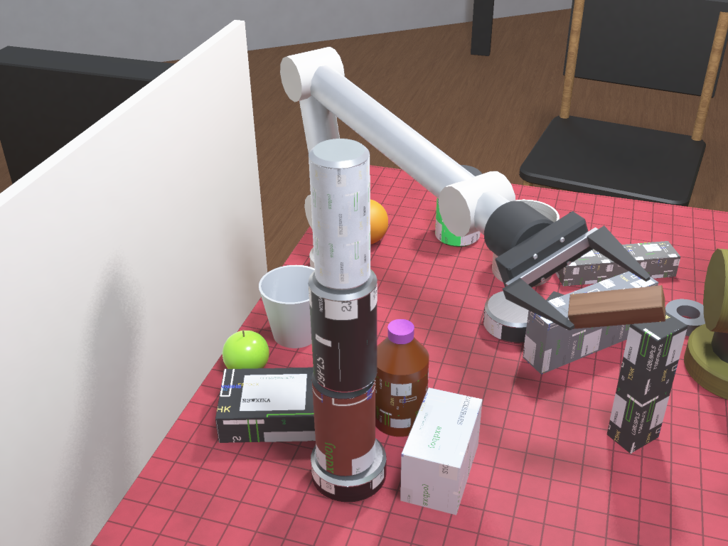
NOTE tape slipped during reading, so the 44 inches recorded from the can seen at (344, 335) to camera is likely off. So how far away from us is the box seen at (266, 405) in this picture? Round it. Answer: 40 inches.
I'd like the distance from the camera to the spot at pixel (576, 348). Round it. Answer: 44 inches.
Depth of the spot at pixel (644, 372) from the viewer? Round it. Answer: 36 inches.
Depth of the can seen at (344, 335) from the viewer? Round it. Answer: 32 inches.
